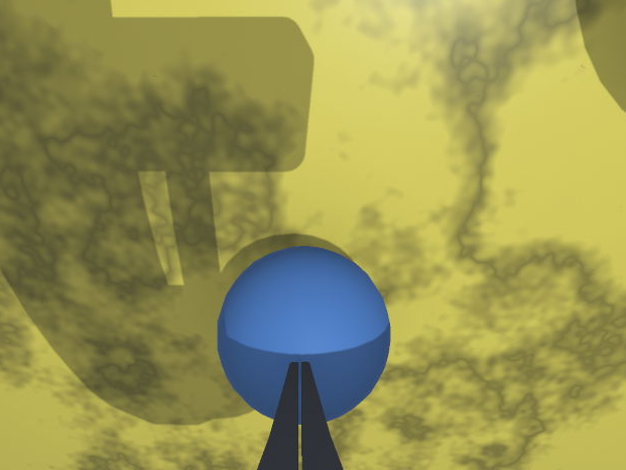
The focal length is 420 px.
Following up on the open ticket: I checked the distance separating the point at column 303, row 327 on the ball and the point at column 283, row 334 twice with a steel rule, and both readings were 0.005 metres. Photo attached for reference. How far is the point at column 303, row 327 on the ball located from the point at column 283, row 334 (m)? 0.005 metres
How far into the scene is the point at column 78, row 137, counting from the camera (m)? 0.122 metres
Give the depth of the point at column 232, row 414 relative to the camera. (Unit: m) 0.177 metres
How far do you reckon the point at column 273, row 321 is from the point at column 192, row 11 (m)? 0.079 metres
